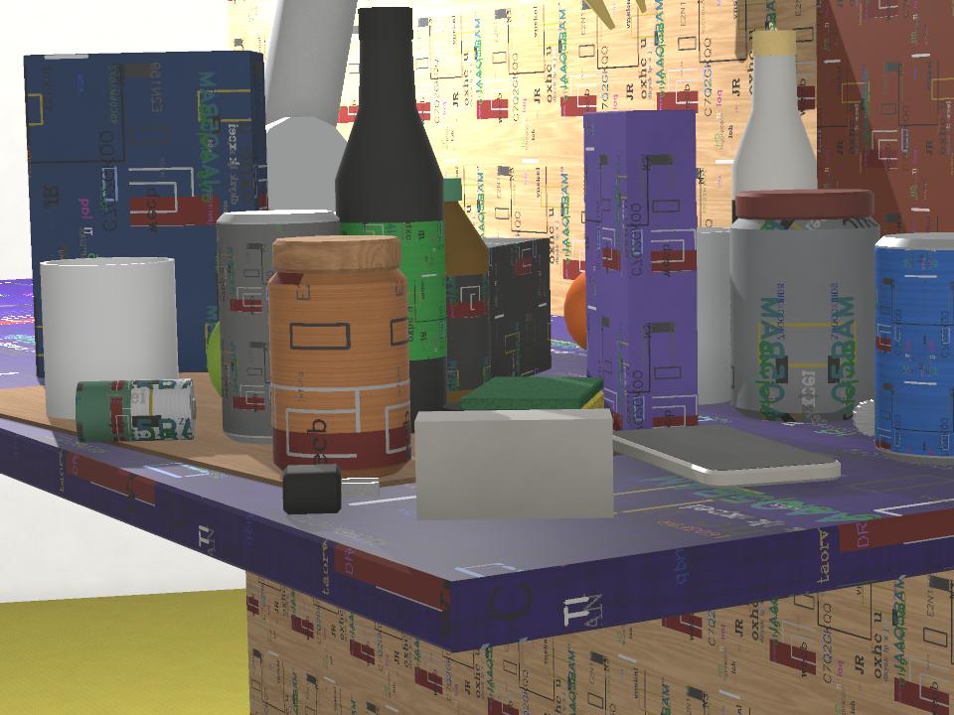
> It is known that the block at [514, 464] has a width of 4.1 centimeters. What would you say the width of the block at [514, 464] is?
4.1 centimeters
